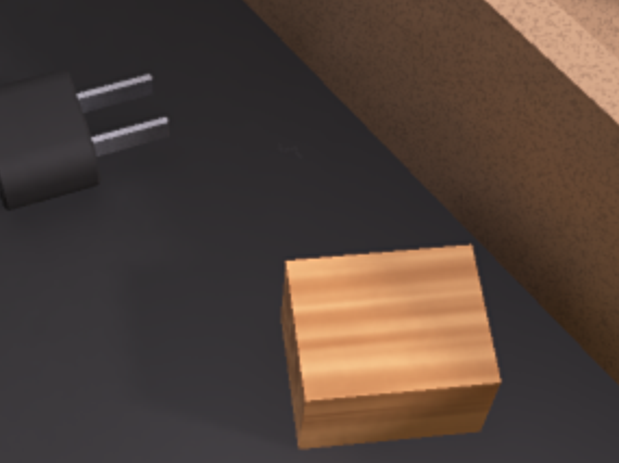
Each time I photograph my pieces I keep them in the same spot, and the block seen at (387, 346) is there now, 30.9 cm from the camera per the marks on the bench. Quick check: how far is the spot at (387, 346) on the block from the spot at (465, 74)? 6 cm
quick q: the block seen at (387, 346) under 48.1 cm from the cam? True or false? True
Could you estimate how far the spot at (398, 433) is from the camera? 32.5 cm
